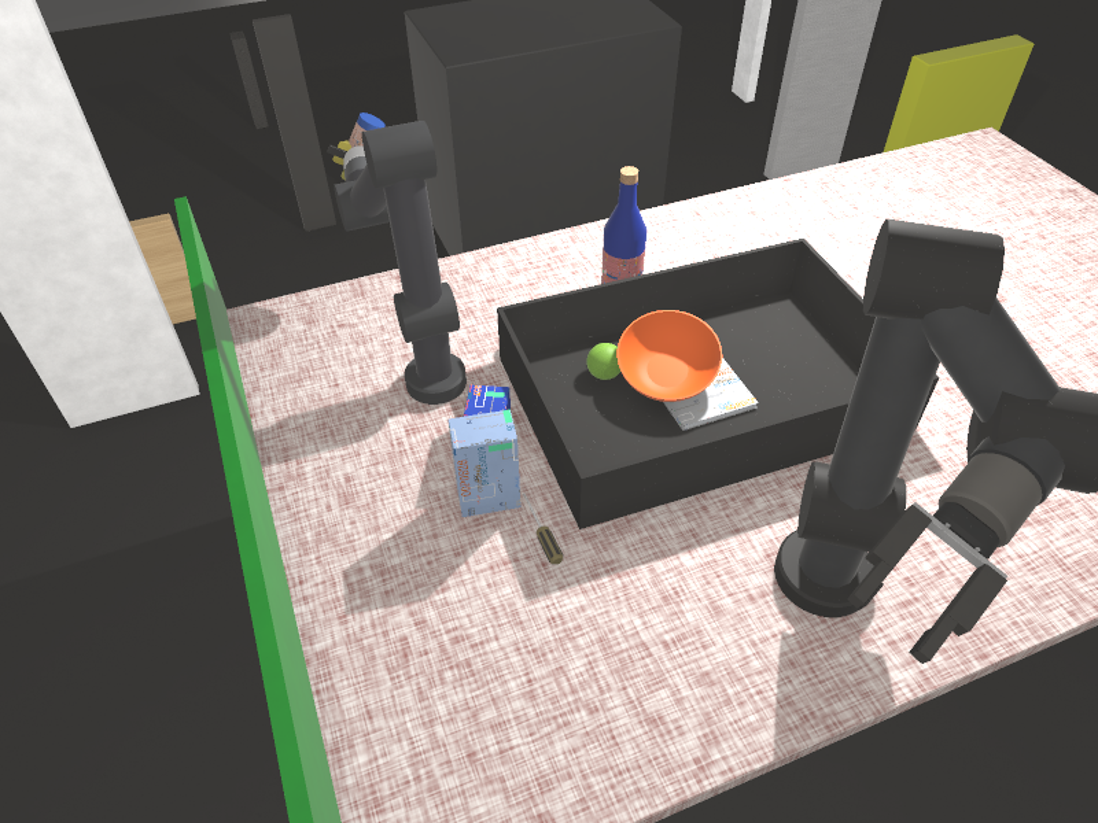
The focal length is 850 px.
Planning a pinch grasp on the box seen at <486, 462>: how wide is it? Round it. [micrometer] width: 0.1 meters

0.1 meters

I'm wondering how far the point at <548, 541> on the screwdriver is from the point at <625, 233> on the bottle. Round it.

0.6 meters

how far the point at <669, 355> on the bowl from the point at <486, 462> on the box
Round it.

0.5 meters

